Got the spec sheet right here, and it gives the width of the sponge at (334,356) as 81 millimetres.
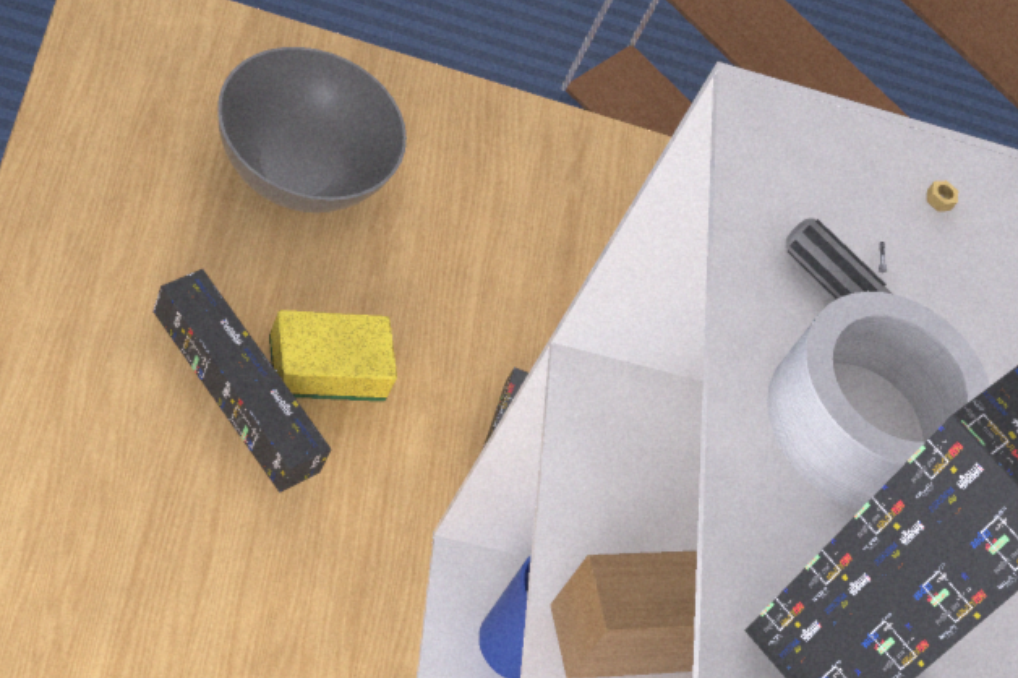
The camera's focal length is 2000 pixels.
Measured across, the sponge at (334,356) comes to 81 millimetres.
